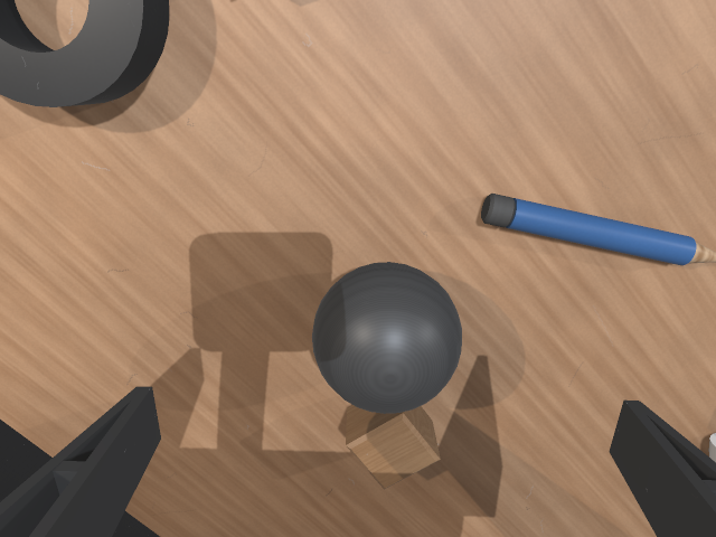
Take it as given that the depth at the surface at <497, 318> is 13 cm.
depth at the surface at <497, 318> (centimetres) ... 13
